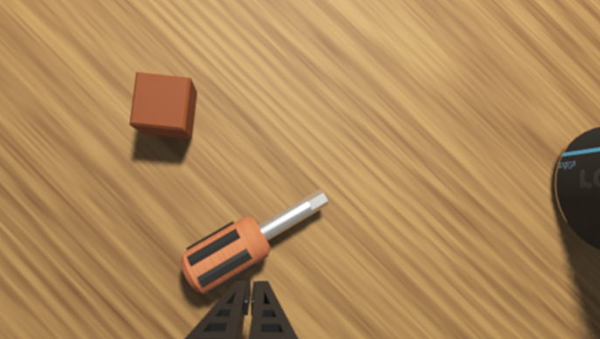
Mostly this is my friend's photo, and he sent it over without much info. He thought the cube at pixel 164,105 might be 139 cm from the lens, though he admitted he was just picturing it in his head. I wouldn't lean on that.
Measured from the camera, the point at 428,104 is 22 cm away.
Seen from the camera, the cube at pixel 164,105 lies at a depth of 17 cm.
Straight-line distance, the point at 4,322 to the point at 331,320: 17 cm.
